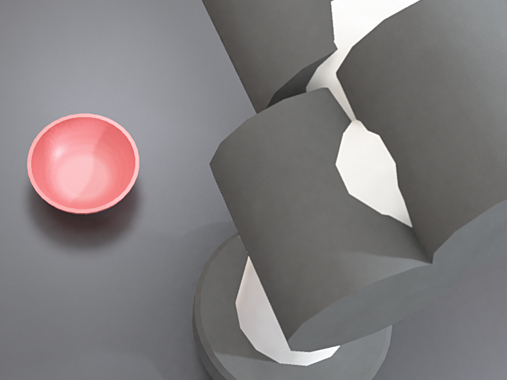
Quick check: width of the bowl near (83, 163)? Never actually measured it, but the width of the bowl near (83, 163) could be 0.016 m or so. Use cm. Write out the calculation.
Distance ≈ 83.2 cm
Edges: (46, 200), (120, 126)
Size in pixels = √((120 − 46)² + (200 − 126)²) = 105 px
Focal length ≈ 1040 px
True size = distance × size in pixels / focal length = 83.2 × 105 / 1040 = 8.4 cm
